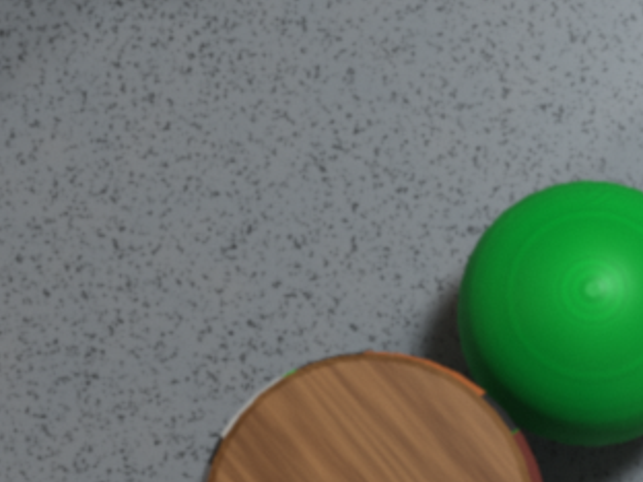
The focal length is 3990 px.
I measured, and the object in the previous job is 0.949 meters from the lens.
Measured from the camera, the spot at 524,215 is 0.987 meters away.
